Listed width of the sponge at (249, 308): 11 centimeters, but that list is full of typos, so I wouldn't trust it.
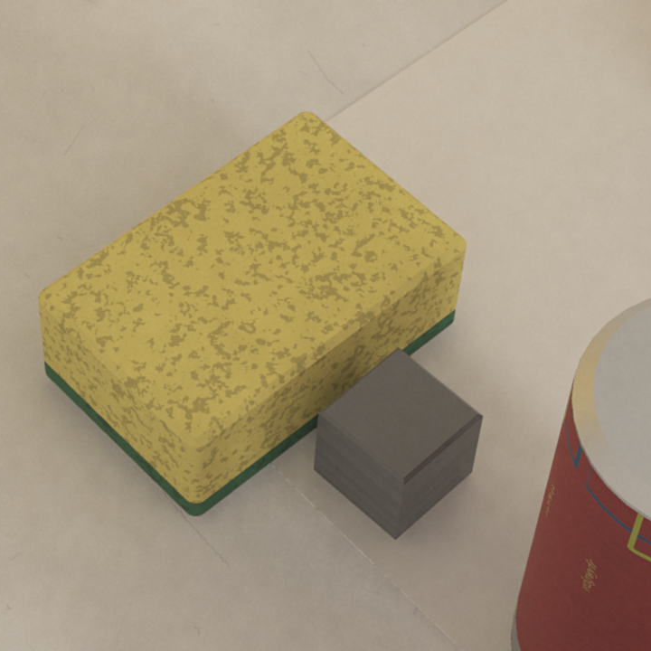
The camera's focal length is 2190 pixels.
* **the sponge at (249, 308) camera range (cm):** 59.3
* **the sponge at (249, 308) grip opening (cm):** 7.2
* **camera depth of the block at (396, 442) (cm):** 57.7
